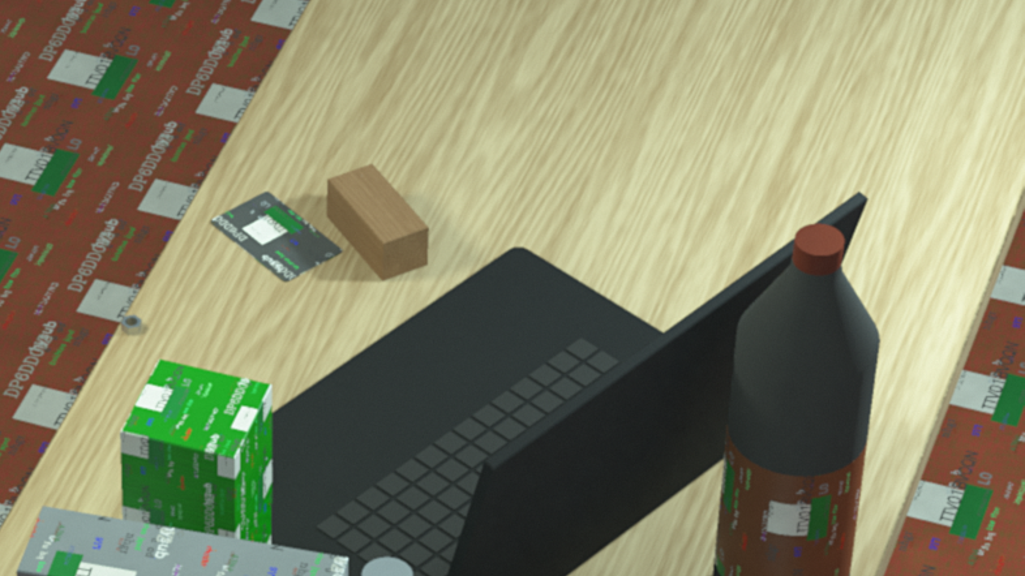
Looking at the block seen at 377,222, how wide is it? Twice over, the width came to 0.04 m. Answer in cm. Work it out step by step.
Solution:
Actual size ≈ 4.0 cm, as given
There's nothing to calculate: the width is 4.0 cm.
